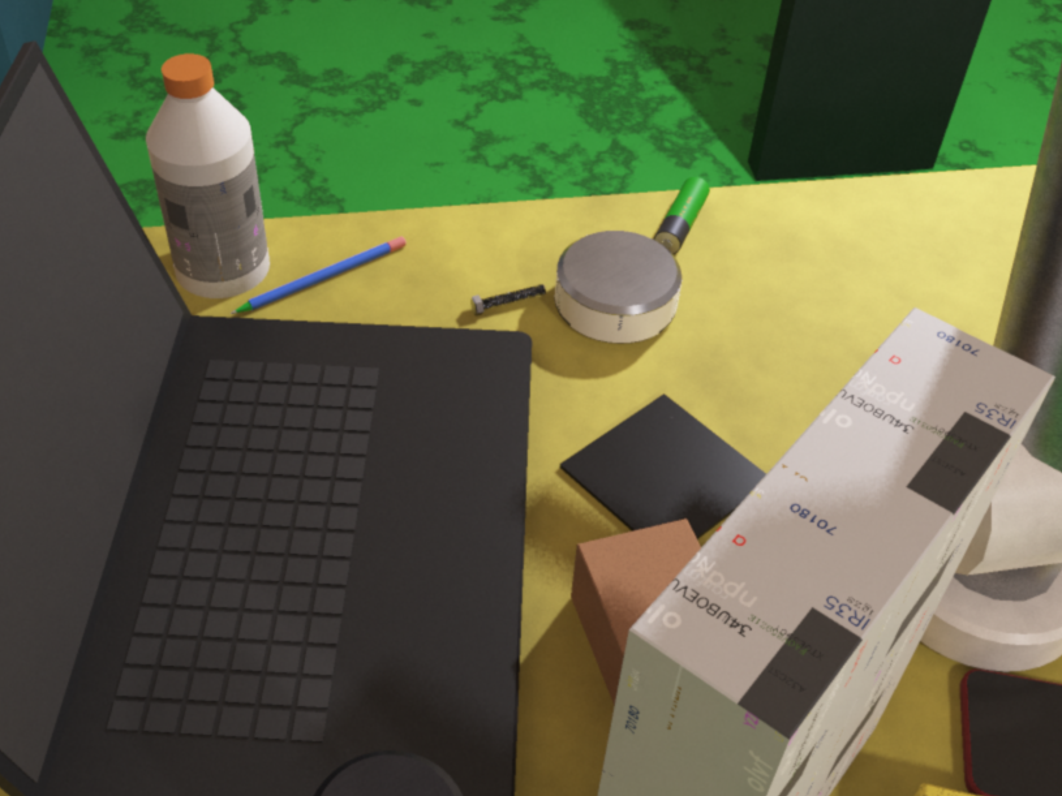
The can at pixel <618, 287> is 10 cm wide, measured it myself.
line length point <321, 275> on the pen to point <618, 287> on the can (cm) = 25.4
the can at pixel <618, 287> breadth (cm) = 10
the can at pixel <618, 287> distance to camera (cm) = 101.4
